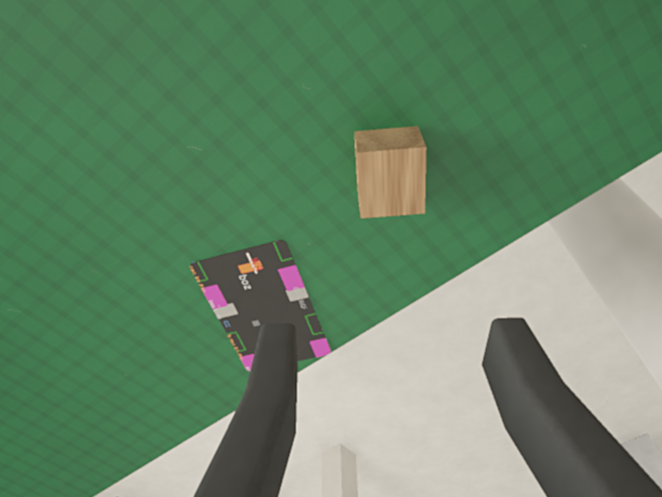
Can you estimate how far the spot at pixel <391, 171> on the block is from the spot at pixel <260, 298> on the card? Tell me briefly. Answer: Estimated: 11.1 centimetres.
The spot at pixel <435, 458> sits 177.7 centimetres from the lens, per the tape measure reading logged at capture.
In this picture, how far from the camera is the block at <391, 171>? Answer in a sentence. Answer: The camera is 22.1 centimetres from the block at <391, 171>.
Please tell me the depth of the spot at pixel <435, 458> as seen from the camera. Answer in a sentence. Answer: It's 177.7 centimetres away.
